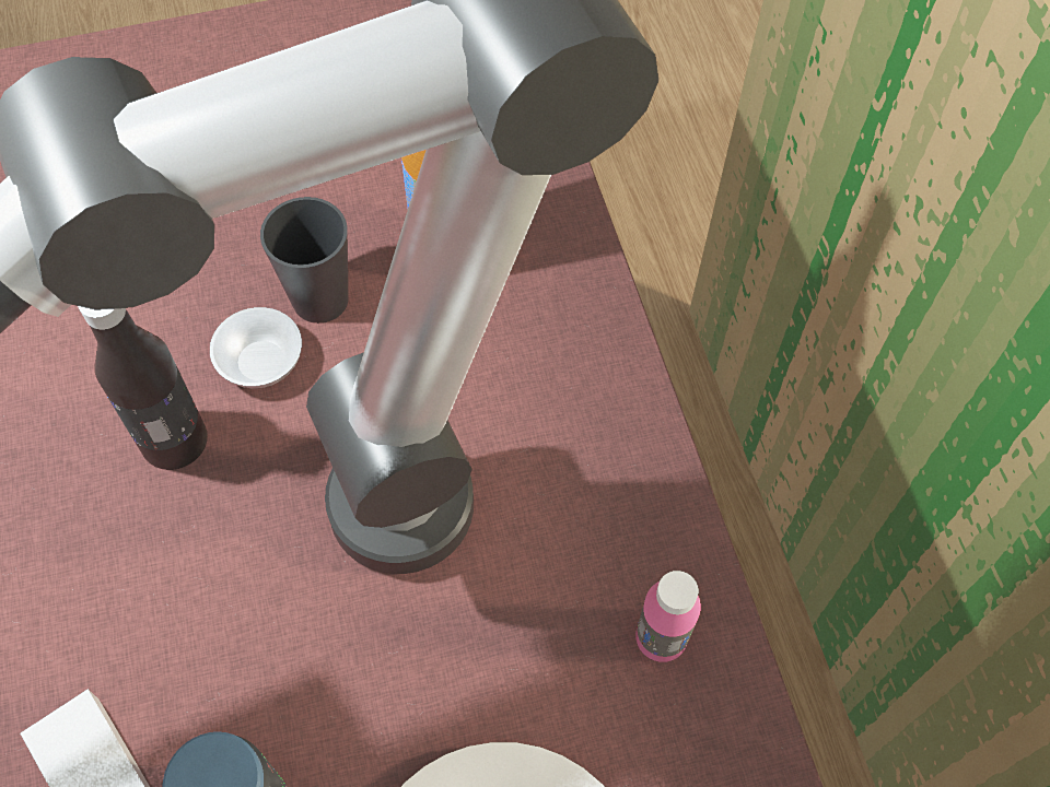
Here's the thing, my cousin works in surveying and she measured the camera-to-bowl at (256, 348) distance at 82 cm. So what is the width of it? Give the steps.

Depth ≈ 82.0 cm (from the question)
Opposite edges: (210, 347), (300, 347)
Apparent size = 300 - 210 = 90 px
Focal length ≈ 1240 px
Actual size = depth * apparent size / focal length = 82.0 * 90 / 1240 = 6.0 cm
